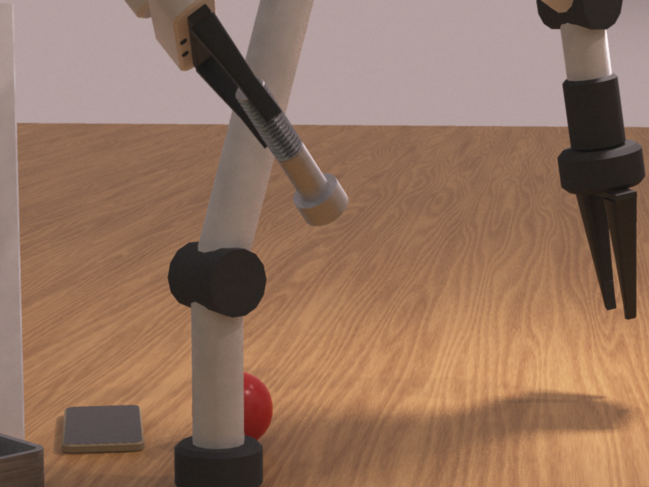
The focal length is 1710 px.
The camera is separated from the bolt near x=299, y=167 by 105.4 cm.
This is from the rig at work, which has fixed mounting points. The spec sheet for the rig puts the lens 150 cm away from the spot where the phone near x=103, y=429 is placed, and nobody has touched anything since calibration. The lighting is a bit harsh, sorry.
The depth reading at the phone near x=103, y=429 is 150 cm.
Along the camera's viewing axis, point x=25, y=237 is 285.9 cm out.
